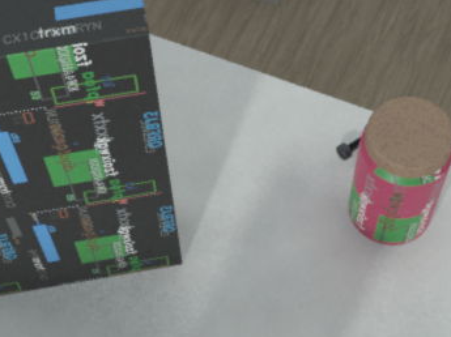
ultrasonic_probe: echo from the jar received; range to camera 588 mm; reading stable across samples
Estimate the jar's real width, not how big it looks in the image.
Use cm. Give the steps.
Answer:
Distance from the camera ≈ 58.8 cm (as stated)
Opposite edges: (356, 162), (444, 179)
Size in the image = √((444 - 356)² + (179 - 162)²) = 90 px
Focal length ≈ 960 px
Actual size = distance from the camera · size in the image / focal length = 58.8 · 90 / 960 = 5.5 cm
